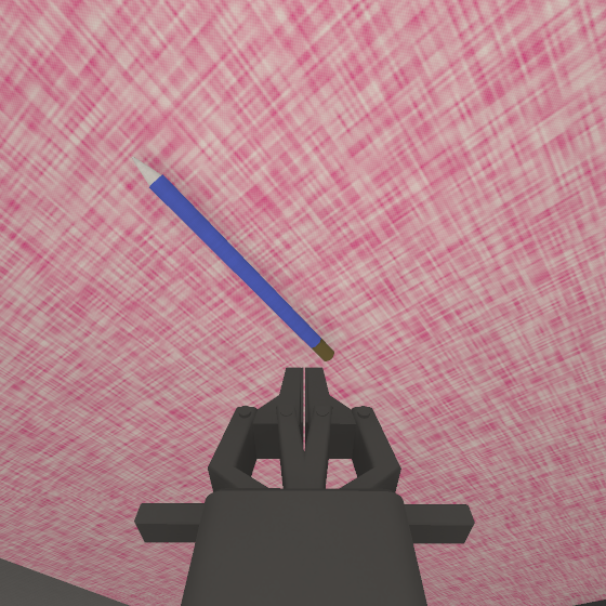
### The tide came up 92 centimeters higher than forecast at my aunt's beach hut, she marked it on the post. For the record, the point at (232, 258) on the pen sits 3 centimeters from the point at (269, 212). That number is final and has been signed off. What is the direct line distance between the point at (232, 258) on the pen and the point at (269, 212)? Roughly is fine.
3 centimeters

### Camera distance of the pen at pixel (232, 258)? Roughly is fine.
18 centimeters

